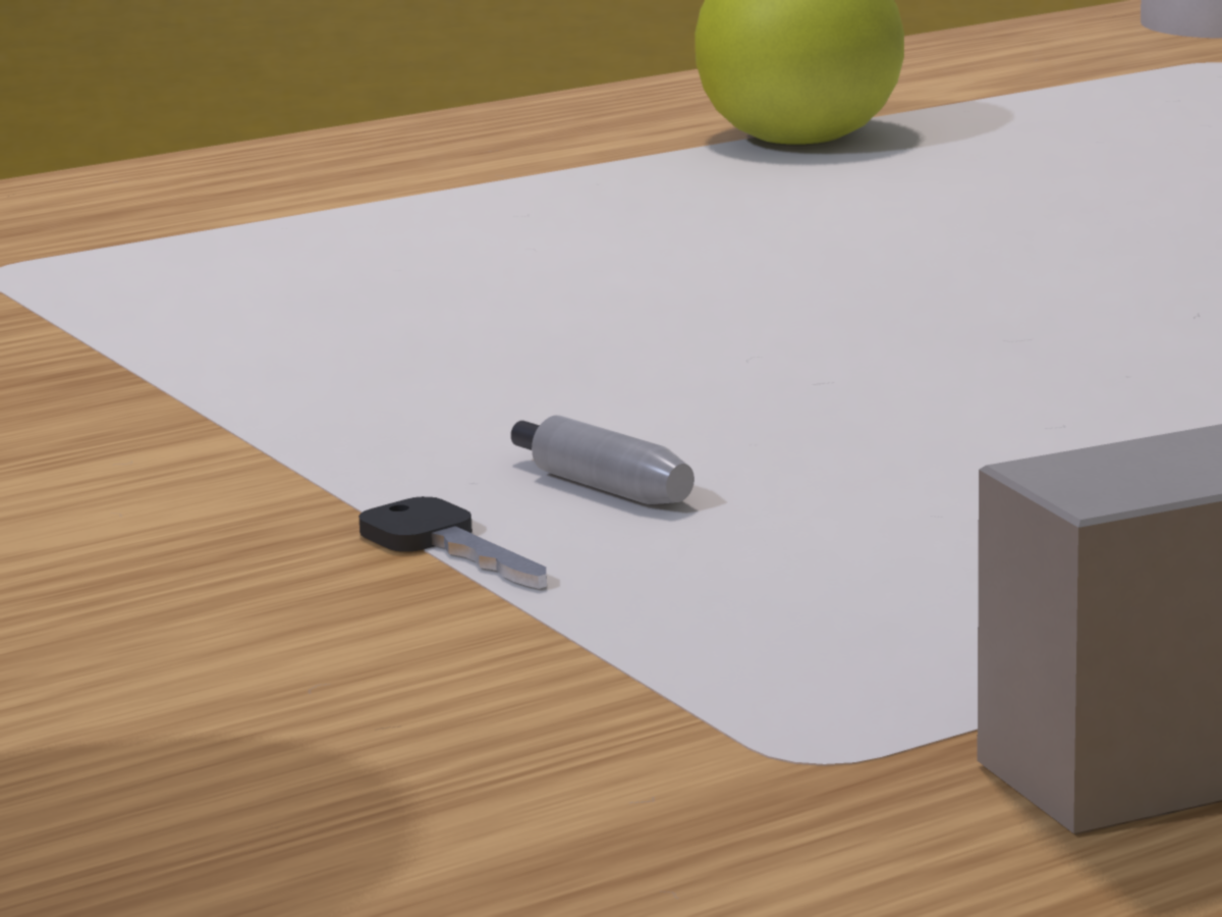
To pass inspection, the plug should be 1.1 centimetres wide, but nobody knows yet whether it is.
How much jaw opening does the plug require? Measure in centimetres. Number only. 1.2
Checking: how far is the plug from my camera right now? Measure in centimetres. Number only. 60.6
